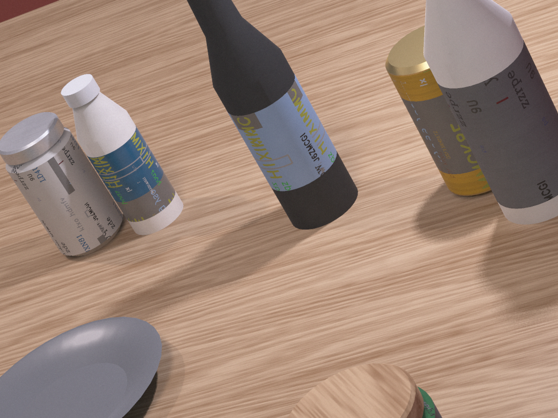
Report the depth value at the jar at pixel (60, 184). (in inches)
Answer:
The jar at pixel (60, 184) sits 62.4 inches from the camera.
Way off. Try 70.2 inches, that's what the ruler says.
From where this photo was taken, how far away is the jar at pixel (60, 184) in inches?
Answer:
The jar at pixel (60, 184) sits 70.2 inches from the camera.
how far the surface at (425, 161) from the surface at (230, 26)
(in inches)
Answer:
Measured point to point, the surface at (425, 161) and the surface at (230, 26) are 8.8 inches apart.
